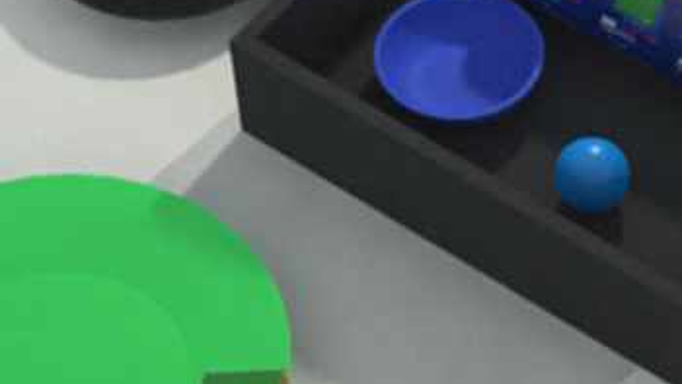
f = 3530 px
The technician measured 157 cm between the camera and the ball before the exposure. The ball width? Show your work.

Depth ≈ 157.0 cm, as given
Opposite edges: (565, 201), (616, 150)
Size in pixels = √((616 − 565)² + (201 − 150)²) = 72 px
Real size = depth × size in pixels / focal length = 157.0 × 72 / 3530 = 3.2 cm
